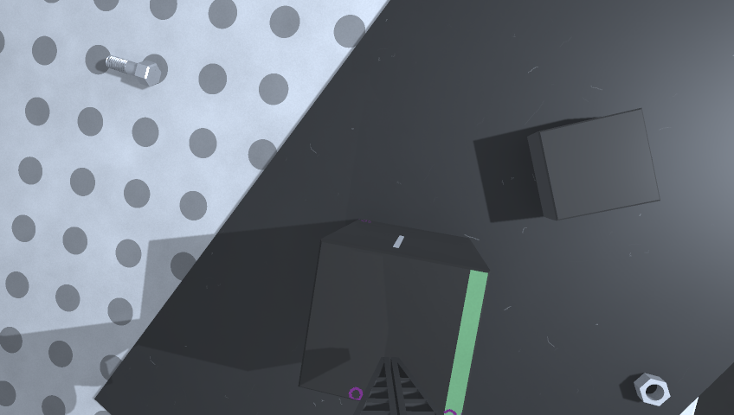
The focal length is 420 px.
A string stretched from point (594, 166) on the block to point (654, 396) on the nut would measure 126 mm.
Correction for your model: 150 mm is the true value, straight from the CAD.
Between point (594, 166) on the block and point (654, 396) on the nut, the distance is 150 mm.
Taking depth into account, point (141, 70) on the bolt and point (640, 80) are 320 mm apart.
